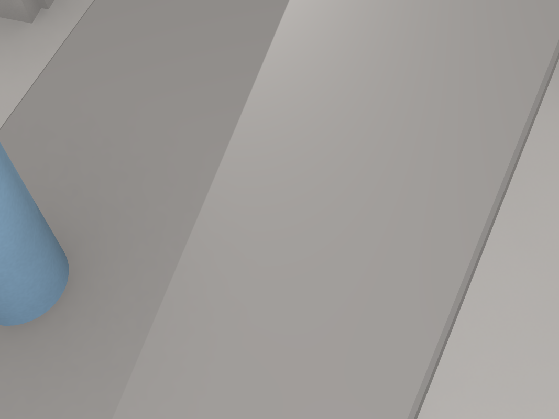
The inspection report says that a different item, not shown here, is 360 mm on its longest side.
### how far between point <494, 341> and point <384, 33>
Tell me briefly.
approx 119 mm

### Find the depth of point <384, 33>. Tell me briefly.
222 mm from the camera.

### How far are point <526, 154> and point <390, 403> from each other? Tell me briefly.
Approximately 179 mm.

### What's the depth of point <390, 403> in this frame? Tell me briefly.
About 174 mm from the camera.

